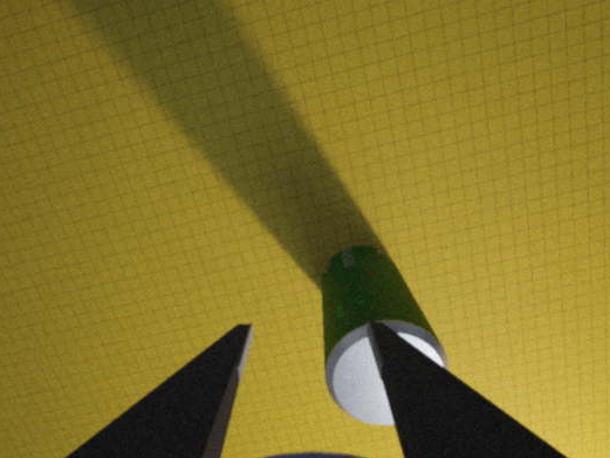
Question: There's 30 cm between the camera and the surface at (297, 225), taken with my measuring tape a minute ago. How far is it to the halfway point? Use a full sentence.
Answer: That would be 15 cm.

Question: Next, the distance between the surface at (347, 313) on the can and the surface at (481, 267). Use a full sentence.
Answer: The surface at (347, 313) on the can and the surface at (481, 267) are 16.6 cm apart.

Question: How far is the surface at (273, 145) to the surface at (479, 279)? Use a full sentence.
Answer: Measured point to point, the surface at (273, 145) and the surface at (479, 279) are 21.6 cm apart.

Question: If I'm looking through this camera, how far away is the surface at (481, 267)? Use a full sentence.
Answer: Seen from the camera, the surface at (481, 267) lies at a depth of 30.7 cm.

